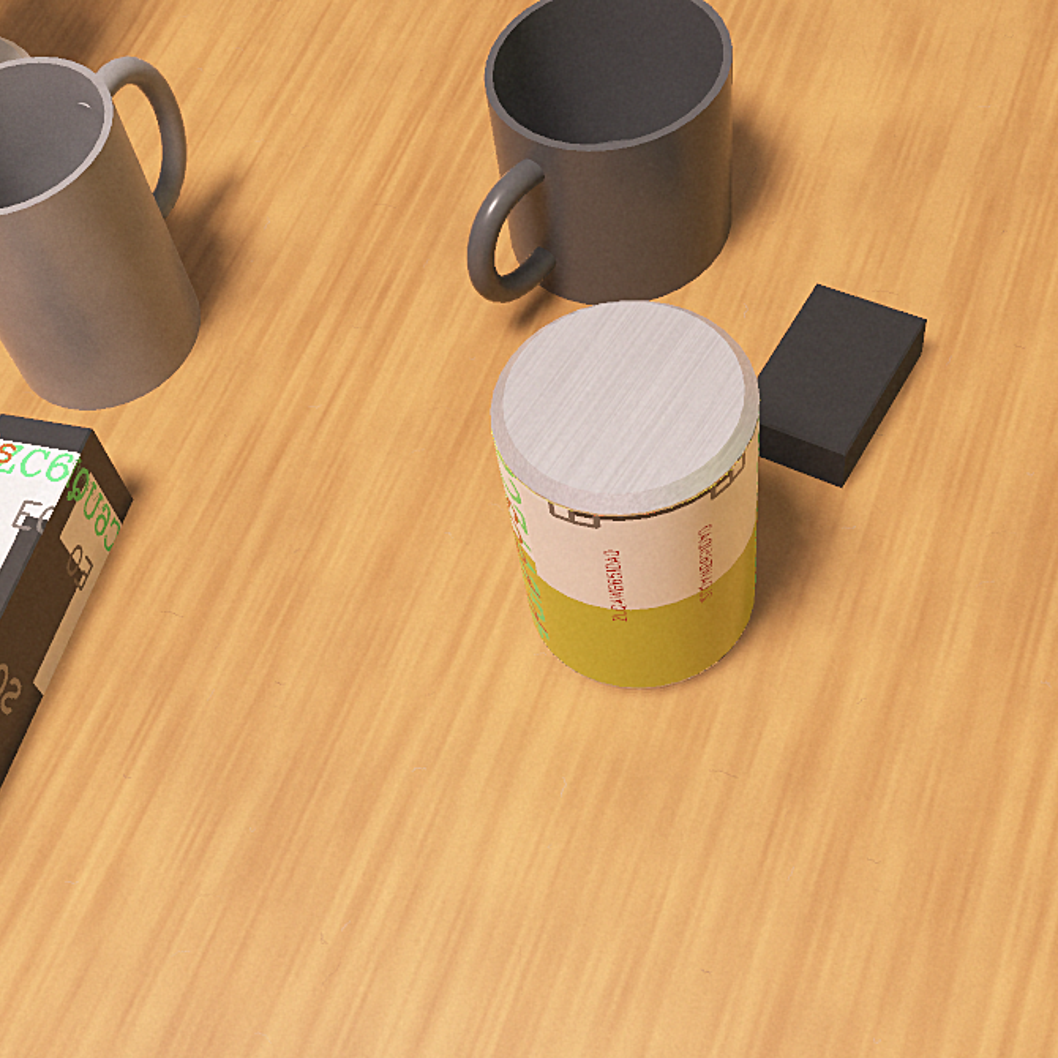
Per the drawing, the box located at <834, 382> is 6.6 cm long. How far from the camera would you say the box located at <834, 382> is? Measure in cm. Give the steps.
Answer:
True size ≈ 6.6 cm (given)
Edge pixels: (781, 463), (876, 303)
Size in the image = √((876 − 781)² + (463 − 303)²) = 186 px
Focal length ≈ 1580 px
Distance = focal length × true size ÷ size in the image = 1580 × 6.6 ÷ 186 = 56.1 cm
